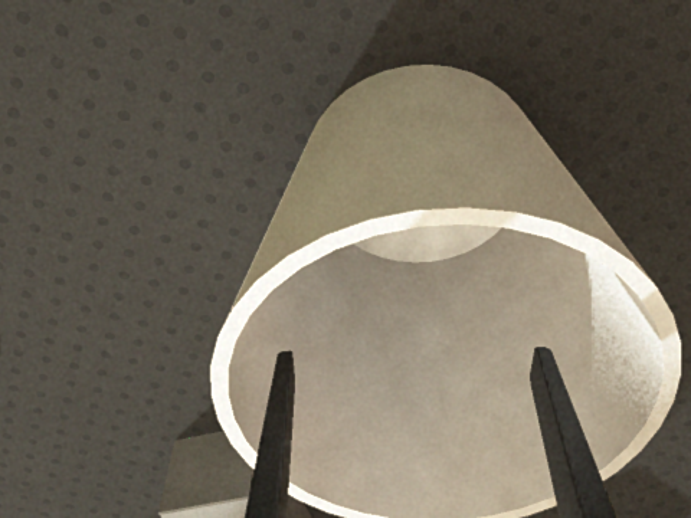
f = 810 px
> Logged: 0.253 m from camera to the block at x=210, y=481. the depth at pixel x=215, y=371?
0.142 m
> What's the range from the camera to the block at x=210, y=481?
0.253 m
